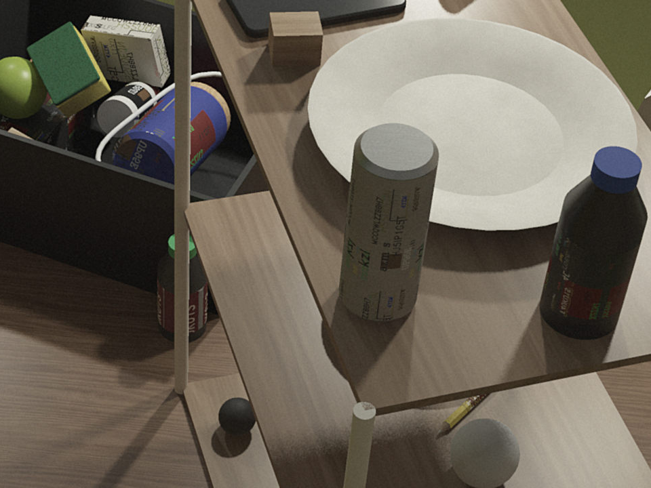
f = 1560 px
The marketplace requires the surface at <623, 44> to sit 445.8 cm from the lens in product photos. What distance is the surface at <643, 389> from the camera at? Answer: about 172 cm
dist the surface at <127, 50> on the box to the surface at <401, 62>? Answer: about 70.4 cm
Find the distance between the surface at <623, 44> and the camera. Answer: about 344.5 cm
